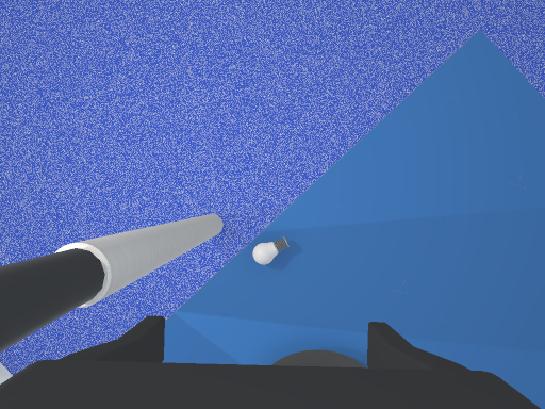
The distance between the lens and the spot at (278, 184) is 131.1 centimetres.
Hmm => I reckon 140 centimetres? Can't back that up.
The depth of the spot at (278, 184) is 131.1 centimetres.
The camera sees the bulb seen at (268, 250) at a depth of 42.5 centimetres.
